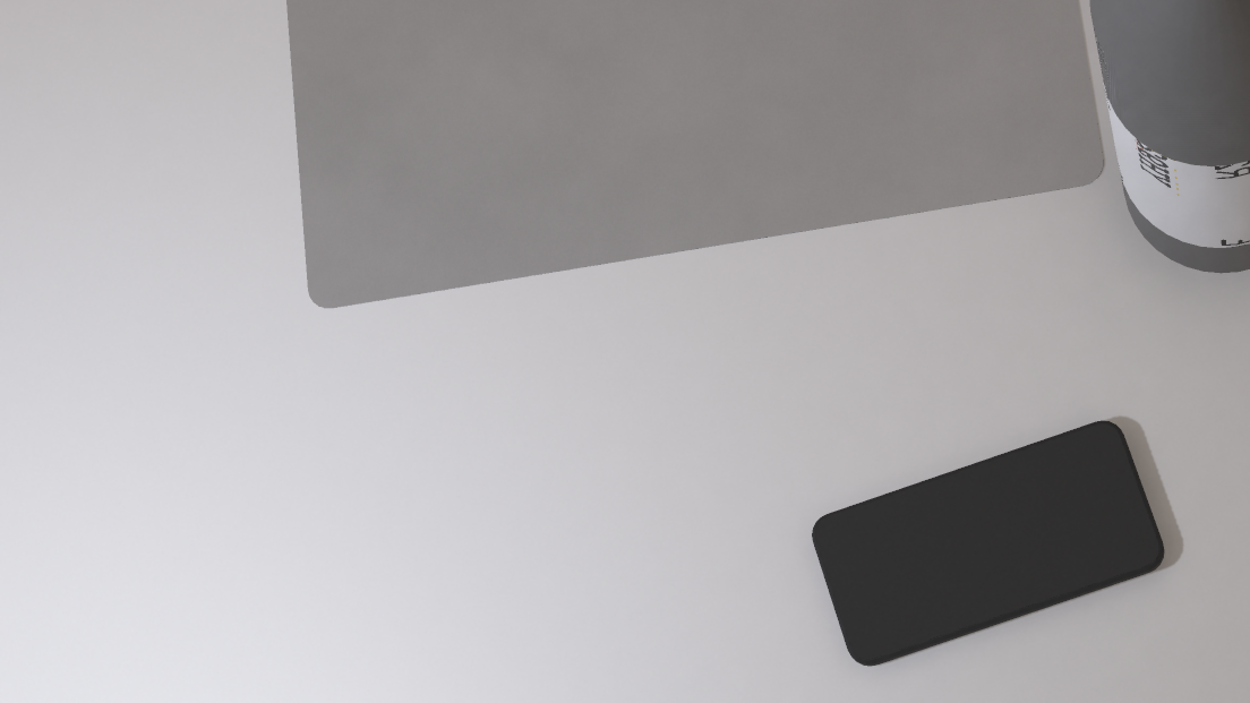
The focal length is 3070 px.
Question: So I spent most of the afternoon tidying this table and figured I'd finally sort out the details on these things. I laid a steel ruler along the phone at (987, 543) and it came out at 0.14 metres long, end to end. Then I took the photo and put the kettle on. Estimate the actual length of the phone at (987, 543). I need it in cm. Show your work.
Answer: Actual size = 14.0 cm (as stated)
Answer: 14.0 cm
